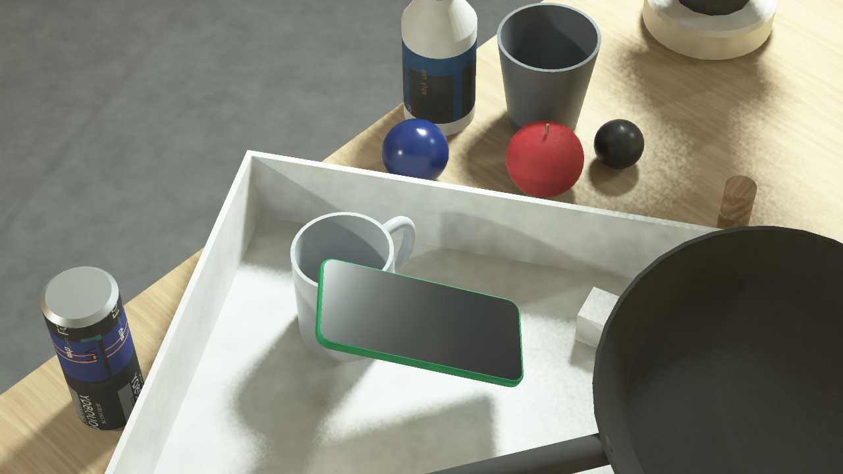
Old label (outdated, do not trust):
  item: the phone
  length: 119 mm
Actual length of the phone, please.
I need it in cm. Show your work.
Distance ≈ 101.5 cm
Edge pixels: (317, 301), (521, 344)
Apparent size = √((521 − 317)² + (344 − 301)²) = 208 px
Focal length ≈ 1430 px
Physical size = distance × apparent size / focal length = 101.5 × 208 / 1430 = 14.8 cm
